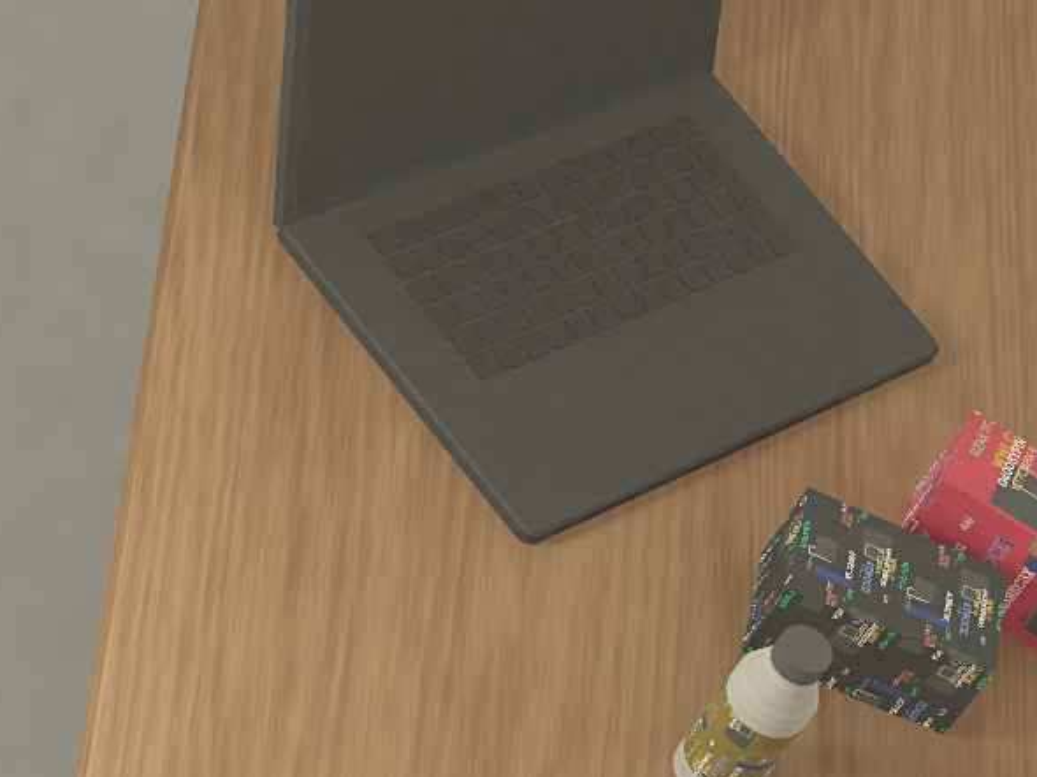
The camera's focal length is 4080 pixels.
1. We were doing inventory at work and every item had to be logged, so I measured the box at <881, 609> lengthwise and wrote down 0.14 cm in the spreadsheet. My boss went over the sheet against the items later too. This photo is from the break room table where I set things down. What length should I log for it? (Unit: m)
I think there's been a mix-up: it looks like 0.14 m, not 0.14 cm.
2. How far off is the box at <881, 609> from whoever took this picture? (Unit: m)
Around 2.26 m
